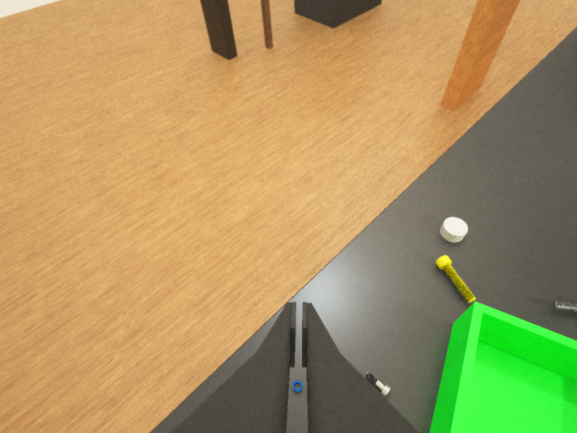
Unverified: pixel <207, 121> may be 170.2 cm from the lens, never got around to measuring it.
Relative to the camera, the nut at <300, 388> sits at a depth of 31.1 cm.
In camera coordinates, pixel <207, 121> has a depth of 207.1 cm.
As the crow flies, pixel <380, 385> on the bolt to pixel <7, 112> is 283.2 cm.
